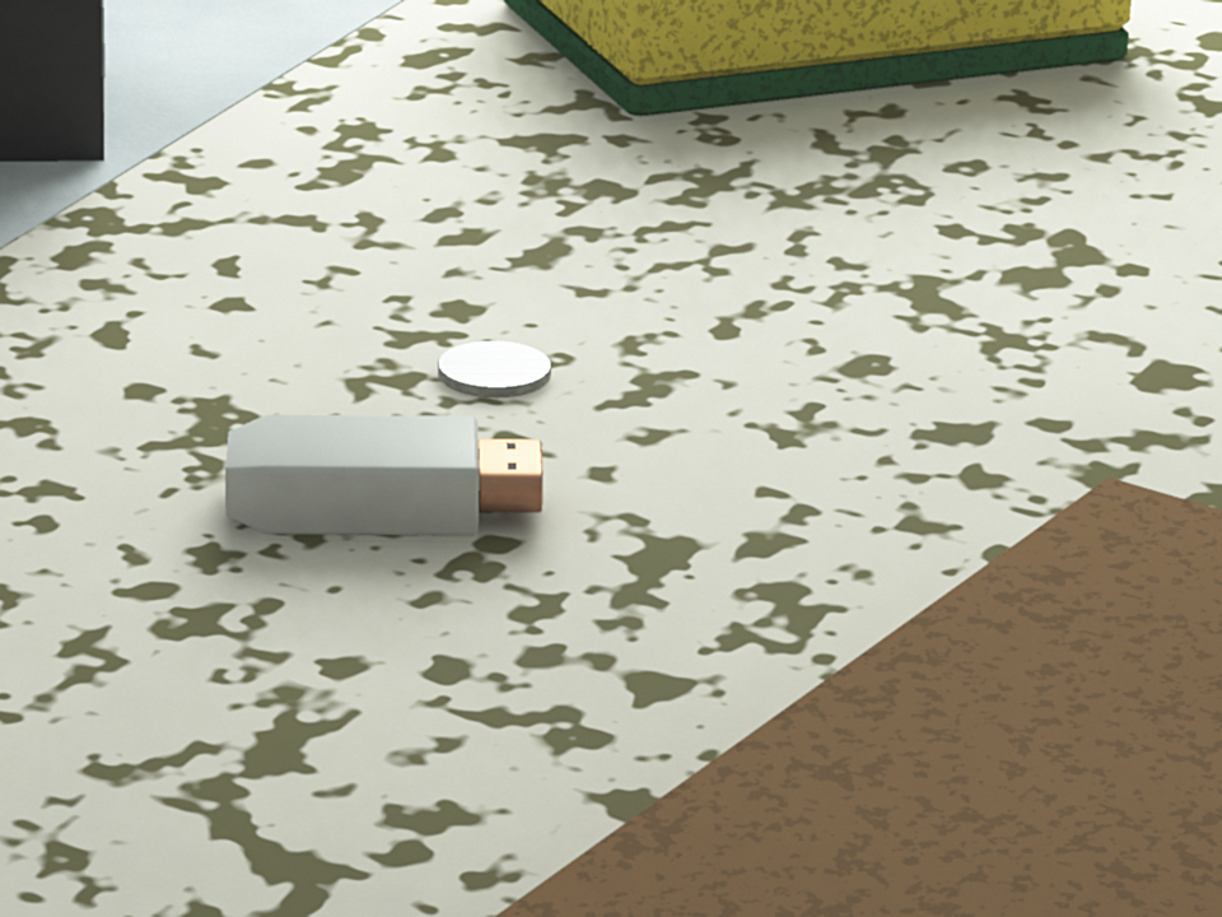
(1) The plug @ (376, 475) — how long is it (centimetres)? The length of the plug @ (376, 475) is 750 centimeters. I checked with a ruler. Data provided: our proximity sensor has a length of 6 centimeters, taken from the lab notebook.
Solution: That 750 centimeters doesn't fit this picture. I'd estimate 5 centimeters.
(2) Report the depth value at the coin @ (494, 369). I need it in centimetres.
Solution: 76 centimeters
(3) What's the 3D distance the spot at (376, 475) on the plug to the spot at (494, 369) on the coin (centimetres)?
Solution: 6 centimeters
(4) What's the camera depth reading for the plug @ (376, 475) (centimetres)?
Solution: 71 centimeters
